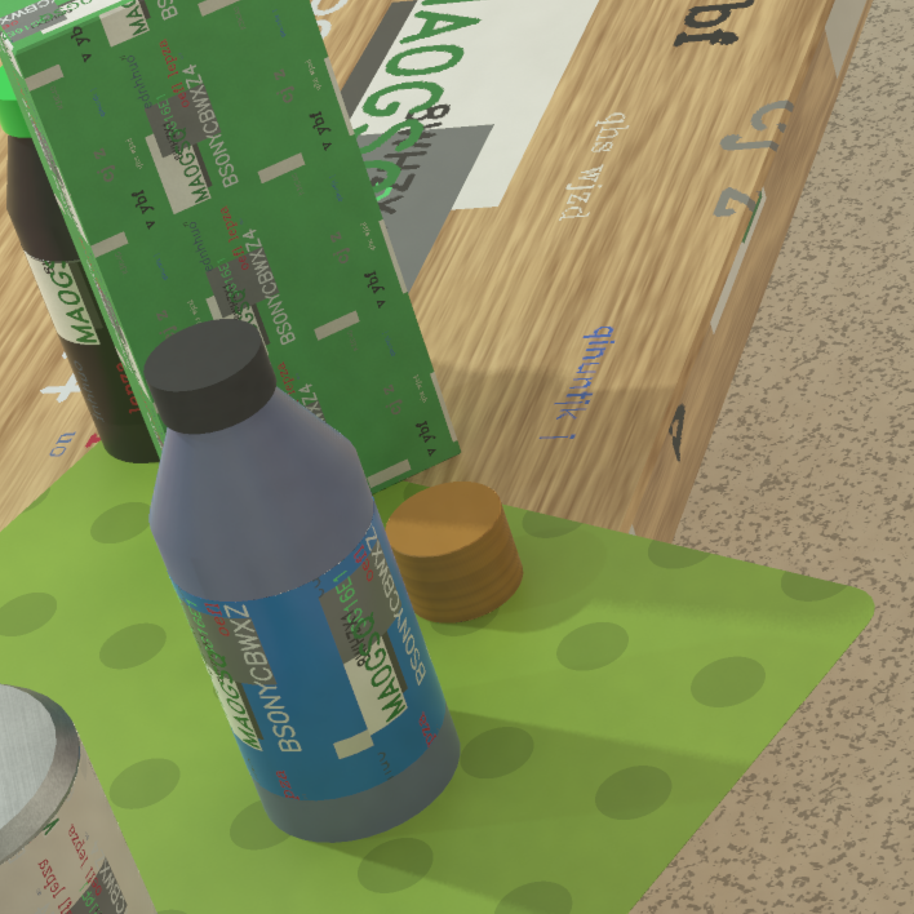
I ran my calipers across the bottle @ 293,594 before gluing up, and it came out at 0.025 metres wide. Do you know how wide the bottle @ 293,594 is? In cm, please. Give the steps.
Actual size = 2.5 cm (your figure)
No estimate is needed, so the answer is 2.5 cm.
